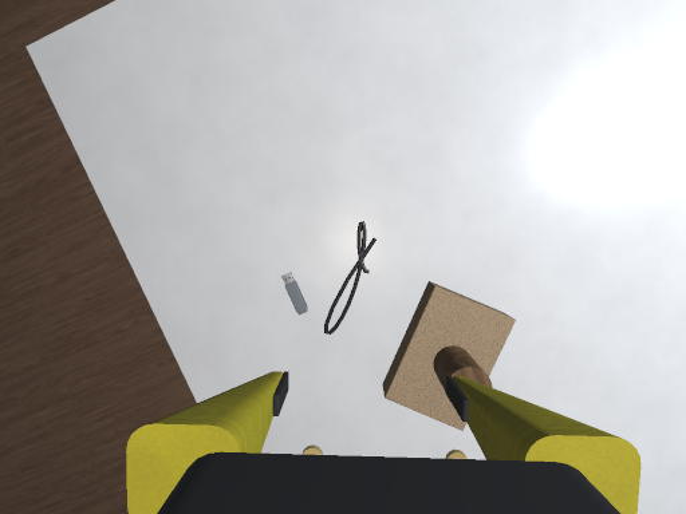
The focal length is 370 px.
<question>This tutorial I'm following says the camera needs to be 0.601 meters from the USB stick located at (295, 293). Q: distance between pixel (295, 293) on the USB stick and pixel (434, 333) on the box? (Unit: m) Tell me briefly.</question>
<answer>Around 0.172 meters.</answer>
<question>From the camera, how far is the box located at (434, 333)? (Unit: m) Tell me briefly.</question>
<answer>Close to 0.417 meters.</answer>
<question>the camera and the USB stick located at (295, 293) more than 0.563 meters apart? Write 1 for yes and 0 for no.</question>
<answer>0</answer>
